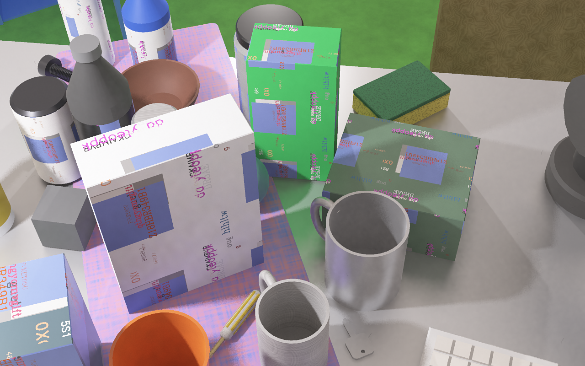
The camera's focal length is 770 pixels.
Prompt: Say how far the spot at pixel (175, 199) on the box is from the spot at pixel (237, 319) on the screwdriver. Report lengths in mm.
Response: approximately 156 mm

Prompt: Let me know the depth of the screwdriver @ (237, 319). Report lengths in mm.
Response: approximately 792 mm

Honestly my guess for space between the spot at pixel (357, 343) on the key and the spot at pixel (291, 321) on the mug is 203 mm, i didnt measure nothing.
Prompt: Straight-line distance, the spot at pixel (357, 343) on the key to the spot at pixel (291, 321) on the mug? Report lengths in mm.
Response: approximately 70 mm

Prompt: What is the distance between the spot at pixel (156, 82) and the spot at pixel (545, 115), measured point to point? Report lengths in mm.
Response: approximately 511 mm

